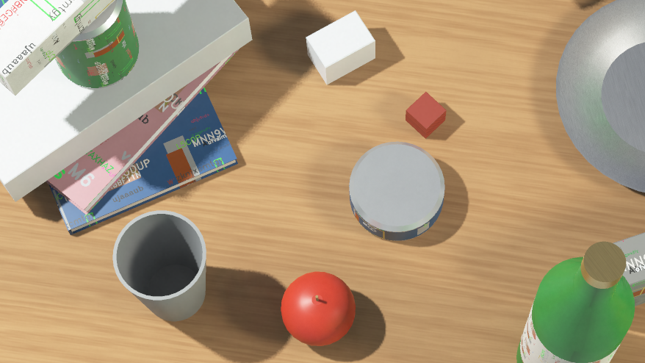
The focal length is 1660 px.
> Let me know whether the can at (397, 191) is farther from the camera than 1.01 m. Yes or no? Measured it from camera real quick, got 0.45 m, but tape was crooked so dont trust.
Yes.
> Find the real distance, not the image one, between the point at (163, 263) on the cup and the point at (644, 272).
~0.42 m.
